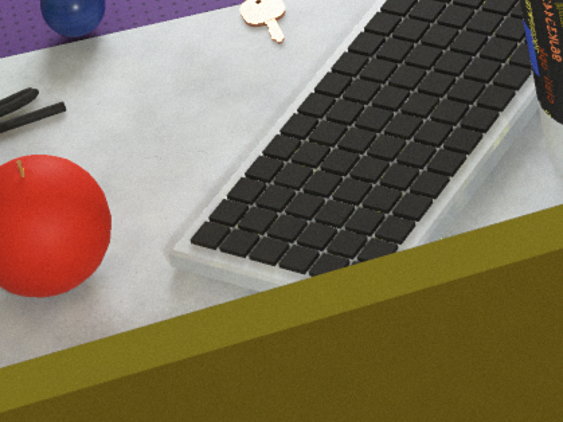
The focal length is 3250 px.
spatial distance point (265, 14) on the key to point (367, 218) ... 220 millimeters
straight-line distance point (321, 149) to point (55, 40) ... 230 millimeters
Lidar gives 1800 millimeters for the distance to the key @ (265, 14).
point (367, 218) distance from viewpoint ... 1635 millimeters
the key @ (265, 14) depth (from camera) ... 1800 millimeters
